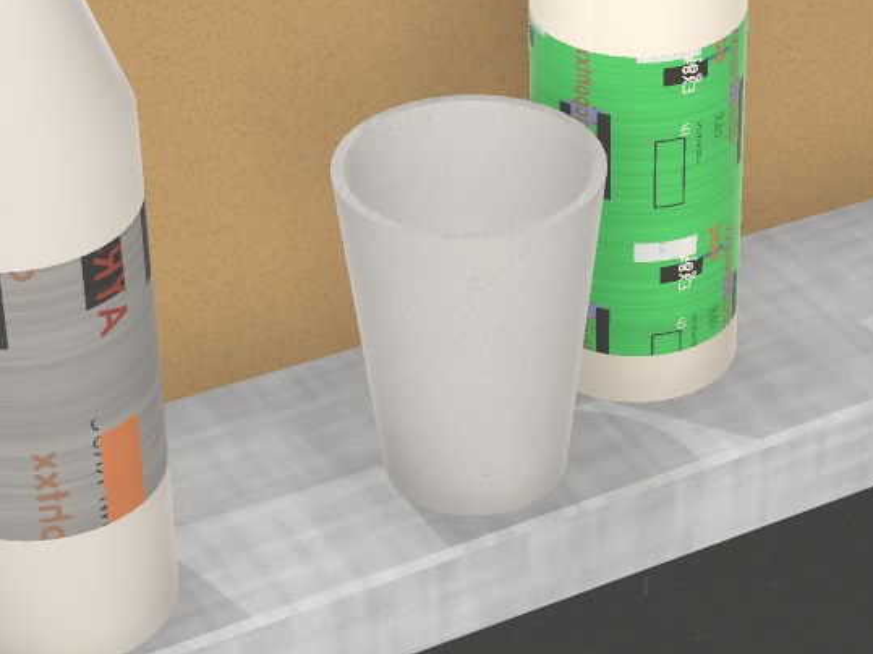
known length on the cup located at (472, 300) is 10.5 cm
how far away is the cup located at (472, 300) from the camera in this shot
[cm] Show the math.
True span = 10.5 cm (as stated)
Endpoints: (455, 96), (530, 502)
Span in pixels = sqrt((530 - 455)**2 + (502 - 96)**2) = 413 px
Focal length ~ 3270 px
Depth = focal length * true span / span in pixels = 3270 * 10.5 / 413 = 83.1 cm
